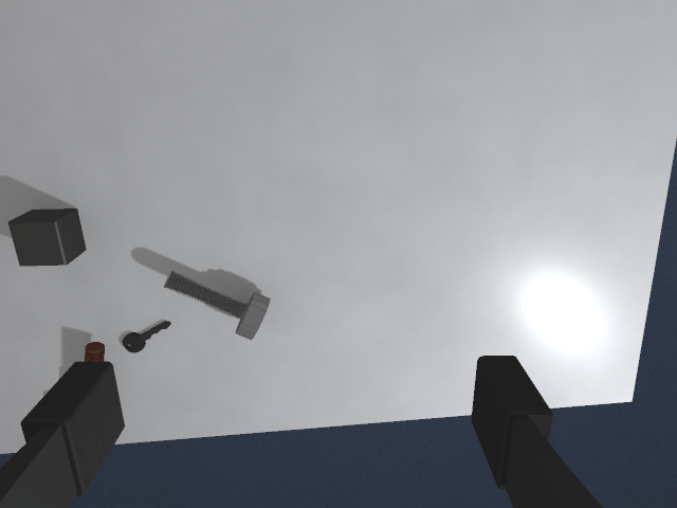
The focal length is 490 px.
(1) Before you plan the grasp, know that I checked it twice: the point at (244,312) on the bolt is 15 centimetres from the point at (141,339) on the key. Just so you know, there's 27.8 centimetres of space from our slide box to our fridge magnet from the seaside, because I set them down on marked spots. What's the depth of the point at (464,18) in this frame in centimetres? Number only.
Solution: 49.2
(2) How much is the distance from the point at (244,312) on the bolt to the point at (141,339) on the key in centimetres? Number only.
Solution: 15
